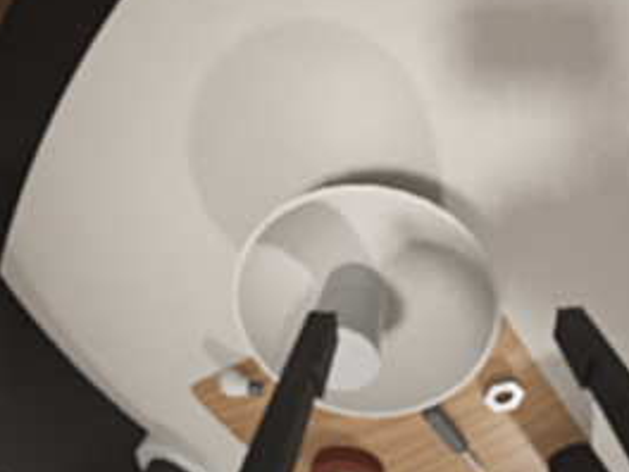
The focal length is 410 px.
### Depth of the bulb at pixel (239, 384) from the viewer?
around 301 mm

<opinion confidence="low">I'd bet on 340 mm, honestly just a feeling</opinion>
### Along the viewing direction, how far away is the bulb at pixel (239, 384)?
around 301 mm

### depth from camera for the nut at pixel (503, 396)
around 275 mm

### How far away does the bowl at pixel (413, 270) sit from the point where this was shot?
around 253 mm

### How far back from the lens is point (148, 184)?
around 280 mm

